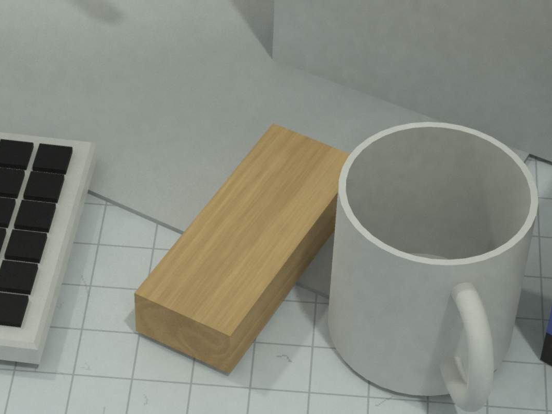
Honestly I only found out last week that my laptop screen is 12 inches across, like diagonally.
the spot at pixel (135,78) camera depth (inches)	35
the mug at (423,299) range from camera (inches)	28
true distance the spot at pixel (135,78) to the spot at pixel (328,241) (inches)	6
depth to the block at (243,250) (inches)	31
